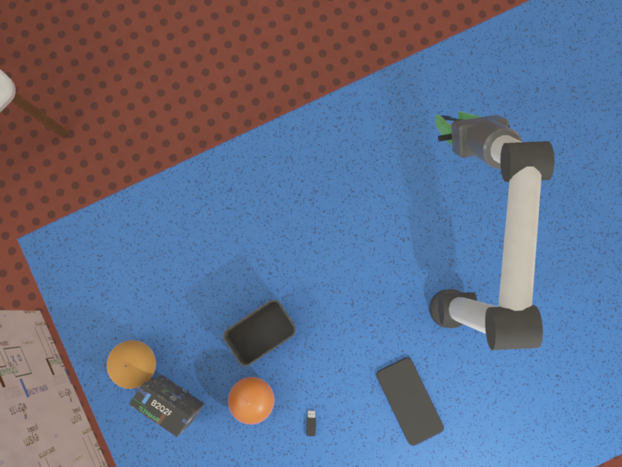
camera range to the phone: 130.1 centimetres.
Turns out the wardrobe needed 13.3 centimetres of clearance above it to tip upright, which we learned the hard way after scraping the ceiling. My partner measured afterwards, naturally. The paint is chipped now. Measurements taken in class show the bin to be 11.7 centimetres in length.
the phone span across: 6.7 centimetres.
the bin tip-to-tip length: 11.7 centimetres.
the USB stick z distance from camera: 129.3 centimetres.
